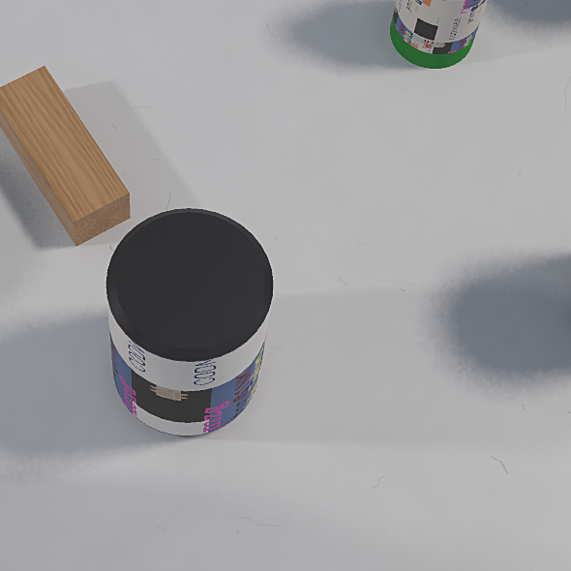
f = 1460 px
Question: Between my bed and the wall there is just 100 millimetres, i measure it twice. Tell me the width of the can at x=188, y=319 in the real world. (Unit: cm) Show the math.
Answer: Depth ≈ 64.3 cm
Opposite edges: (109, 328), (269, 315)
Size in the image = √((269 − 109)² + (328 − 315)²) = 161 px
Physical size = depth × size in the image ÷ focal length = 64.3 × 161 ÷ 1460 = 7.1 cm
